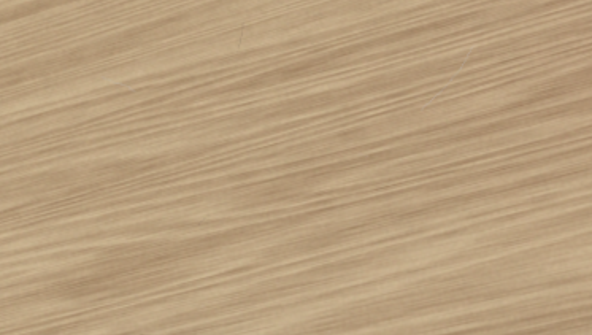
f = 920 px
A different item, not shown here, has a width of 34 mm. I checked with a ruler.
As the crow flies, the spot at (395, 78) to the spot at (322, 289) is 64 mm.
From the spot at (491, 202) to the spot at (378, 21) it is 76 mm.
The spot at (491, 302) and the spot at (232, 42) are 125 mm apart.
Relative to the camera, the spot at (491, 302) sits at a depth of 181 mm.
